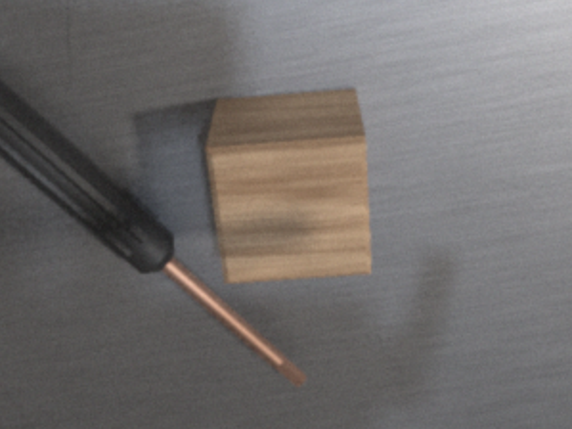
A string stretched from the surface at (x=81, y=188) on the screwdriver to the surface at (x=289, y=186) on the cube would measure 5.9 centimeters.
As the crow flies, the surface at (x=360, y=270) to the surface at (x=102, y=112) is 8 centimeters.
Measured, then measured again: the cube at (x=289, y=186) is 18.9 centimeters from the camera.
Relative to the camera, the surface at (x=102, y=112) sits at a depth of 21.9 centimeters.
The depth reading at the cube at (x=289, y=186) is 18.9 centimeters.
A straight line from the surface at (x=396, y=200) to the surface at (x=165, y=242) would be 6.4 centimeters long.
